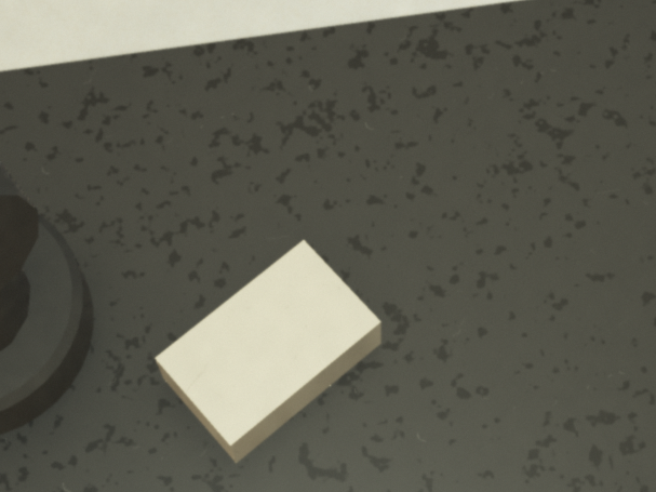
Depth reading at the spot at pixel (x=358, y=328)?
66.6 cm
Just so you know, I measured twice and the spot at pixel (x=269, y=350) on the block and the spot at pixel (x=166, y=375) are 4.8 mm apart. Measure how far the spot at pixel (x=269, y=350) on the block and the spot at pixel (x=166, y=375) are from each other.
That 4.8 mm doesn't fit this picture. I'd estimate 4.8 cm.
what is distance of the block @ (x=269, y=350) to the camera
66.3 cm
